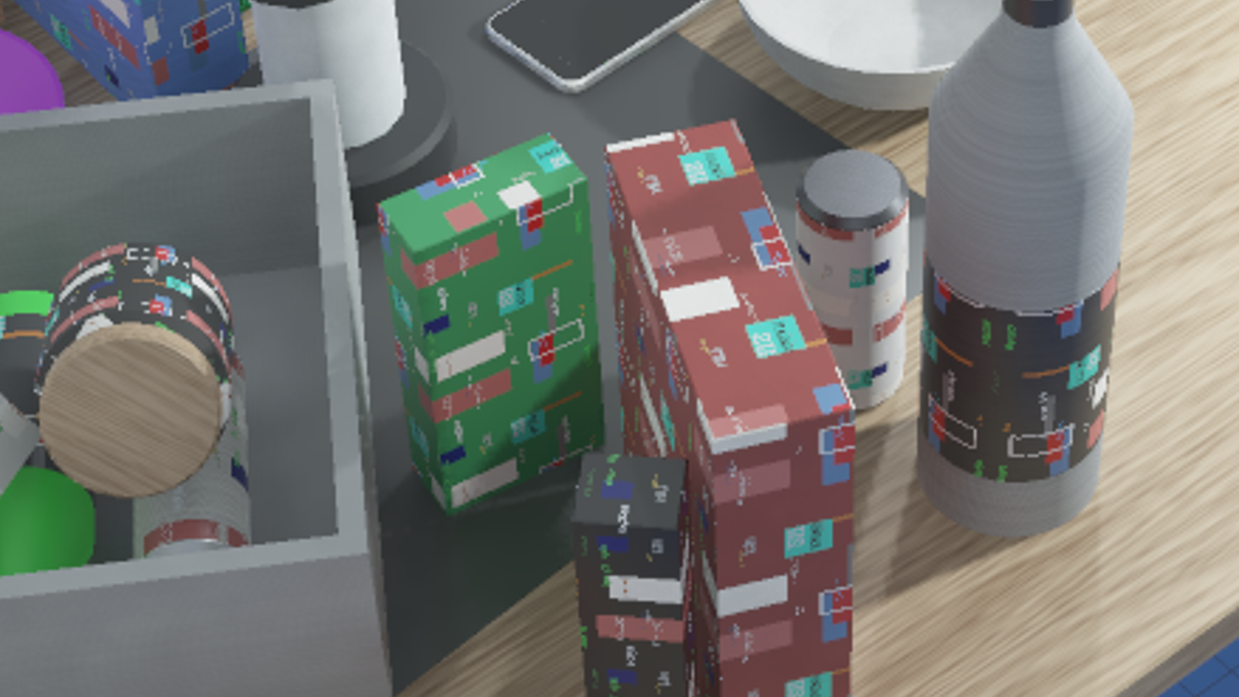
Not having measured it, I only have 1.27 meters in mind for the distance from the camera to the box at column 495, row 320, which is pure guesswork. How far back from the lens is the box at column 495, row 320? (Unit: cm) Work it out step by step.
Actual size: about 9.2 cm
Edges: (397, 338), (593, 311)
Apparent size = sqrt((593 - 397)^2 + (338 - 311)^2) = 198 px
Focal length: about 3060 px
Distance = focal length * actual size / apparent size = 3060 * 9.2 / 198 = 142.2 cm
